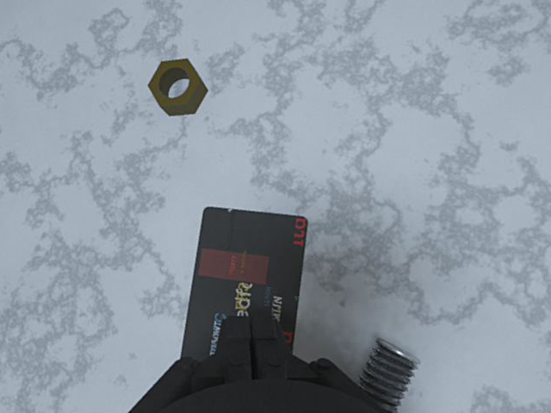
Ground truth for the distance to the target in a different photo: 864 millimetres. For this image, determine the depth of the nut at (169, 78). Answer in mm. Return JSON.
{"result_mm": 244}
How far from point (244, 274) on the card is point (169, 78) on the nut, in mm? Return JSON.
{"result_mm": 112}
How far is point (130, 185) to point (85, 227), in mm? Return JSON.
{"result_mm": 34}
